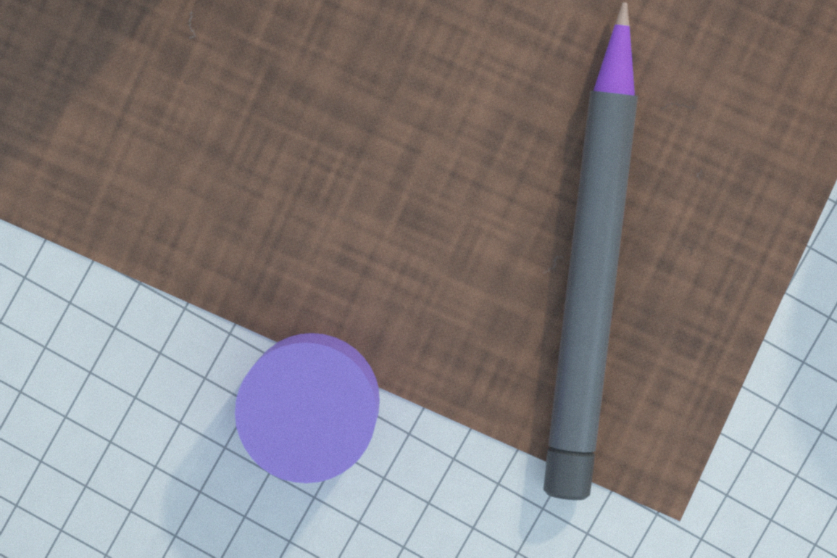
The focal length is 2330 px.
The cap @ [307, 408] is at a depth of 507 millimetres.
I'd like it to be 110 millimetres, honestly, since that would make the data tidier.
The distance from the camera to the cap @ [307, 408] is 507 millimetres.
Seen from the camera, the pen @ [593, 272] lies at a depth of 516 millimetres.
